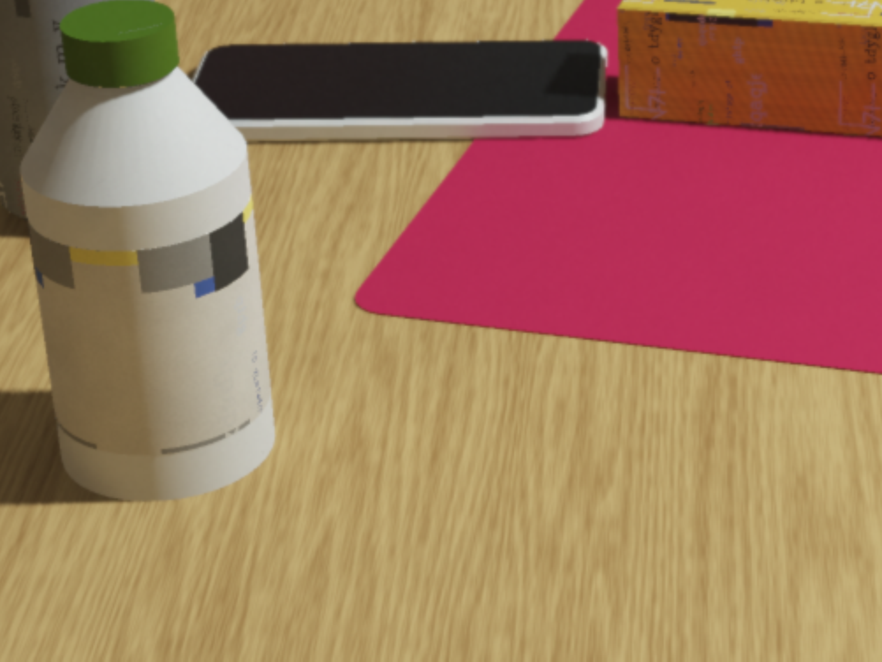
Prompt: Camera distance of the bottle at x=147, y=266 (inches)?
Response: approximately 26.5 inches

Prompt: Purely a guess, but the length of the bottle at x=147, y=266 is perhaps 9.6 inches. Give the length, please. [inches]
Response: approximately 5.5 inches

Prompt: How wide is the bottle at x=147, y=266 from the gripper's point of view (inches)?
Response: approximately 2.3 inches

